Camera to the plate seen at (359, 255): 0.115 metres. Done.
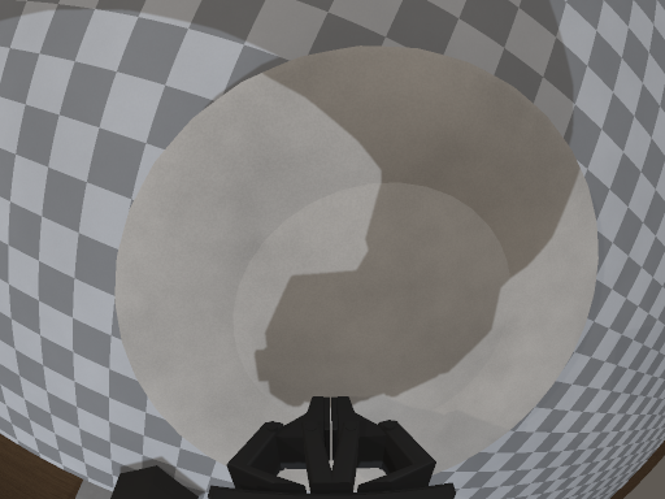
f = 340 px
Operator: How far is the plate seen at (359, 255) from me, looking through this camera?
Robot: 0.115 metres
